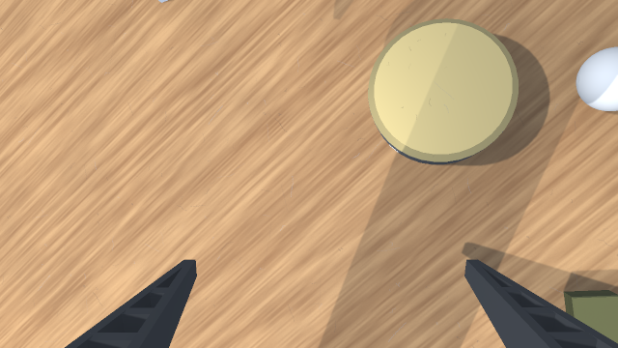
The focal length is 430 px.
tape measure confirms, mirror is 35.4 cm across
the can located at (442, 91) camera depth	24.9 cm
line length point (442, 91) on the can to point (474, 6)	7.5 cm
